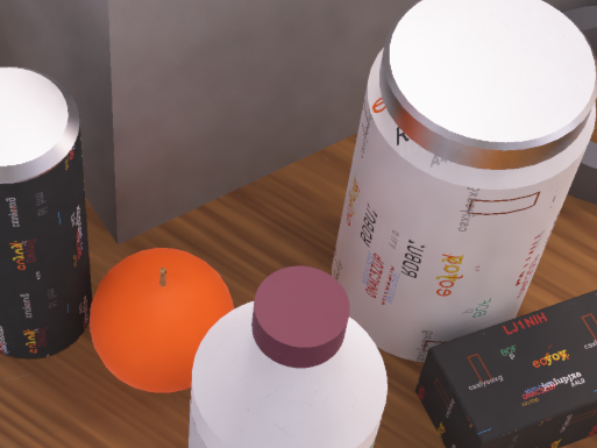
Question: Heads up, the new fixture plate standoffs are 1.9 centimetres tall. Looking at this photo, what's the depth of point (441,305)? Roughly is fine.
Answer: 57 centimetres

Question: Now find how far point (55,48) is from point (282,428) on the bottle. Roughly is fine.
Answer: 22 centimetres

